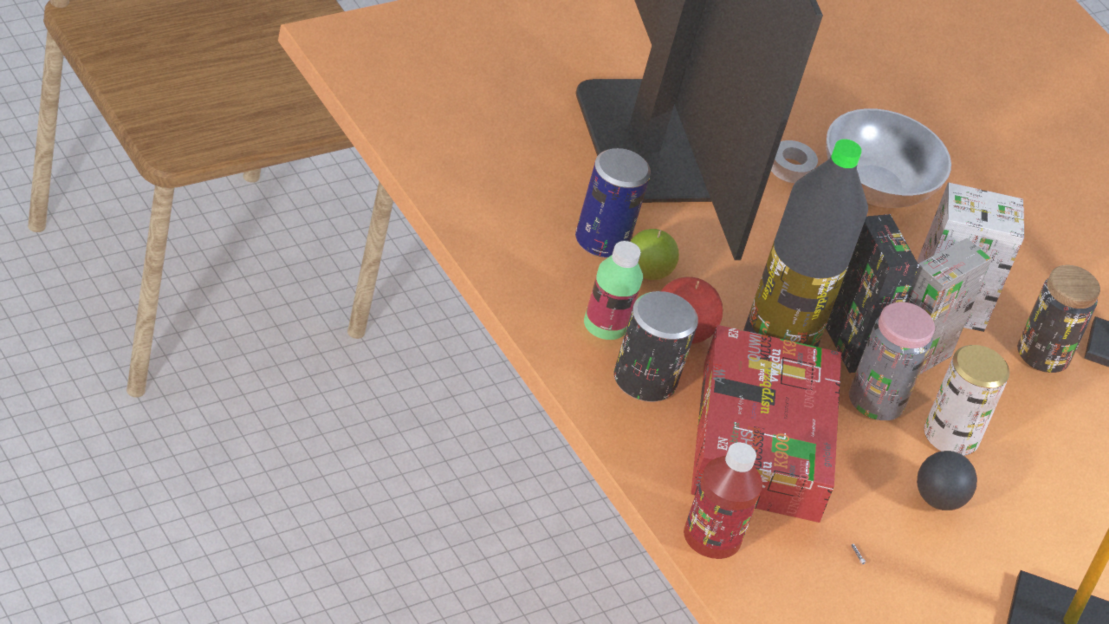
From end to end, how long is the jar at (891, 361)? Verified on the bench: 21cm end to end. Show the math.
Real size ≈ 21.0 cm (given)
No estimate is needed, so the answer is 21.0 cm.
